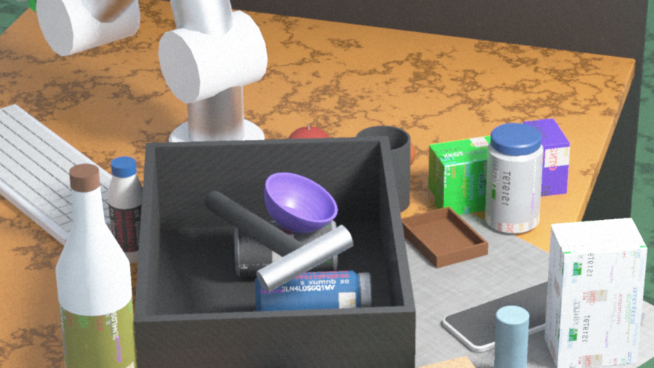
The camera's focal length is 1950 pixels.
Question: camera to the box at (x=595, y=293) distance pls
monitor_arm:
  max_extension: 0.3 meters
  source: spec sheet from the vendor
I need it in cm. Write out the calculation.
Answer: True size ≈ 16.8 cm
Endpoints: (591, 366), (599, 220)
Size in the image = √((599 - 591)² + (366 - 220)²) = 146 px
Depth = focal length × true size / size in the image = 1950 × 16.8 / 146 = 224.4 cm
